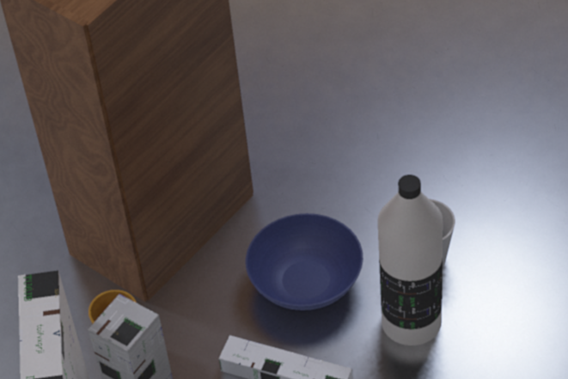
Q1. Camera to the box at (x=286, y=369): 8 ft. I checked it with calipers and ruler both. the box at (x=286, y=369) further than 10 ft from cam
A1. No

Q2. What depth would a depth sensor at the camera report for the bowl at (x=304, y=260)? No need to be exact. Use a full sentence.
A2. The range from the camera to the bowl at (x=304, y=260) is 9 ft.

